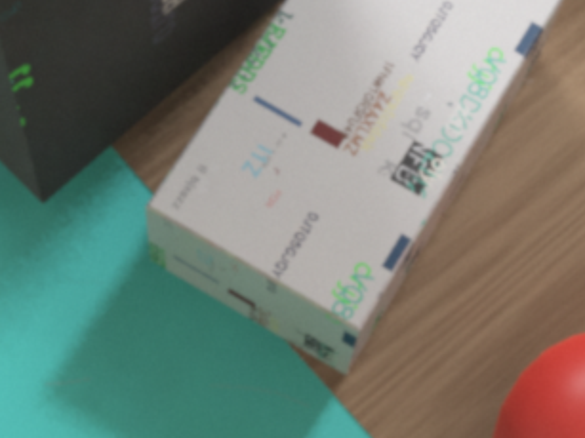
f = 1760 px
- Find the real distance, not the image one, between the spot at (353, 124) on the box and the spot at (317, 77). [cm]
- about 1.6 centimetres
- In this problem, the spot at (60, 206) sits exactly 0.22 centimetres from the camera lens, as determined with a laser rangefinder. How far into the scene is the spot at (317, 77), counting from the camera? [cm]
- about 44.2 centimetres
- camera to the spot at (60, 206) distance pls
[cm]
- It looks closer to 47.5 centimetres, so I'd double-check that 0.22 centimetres.
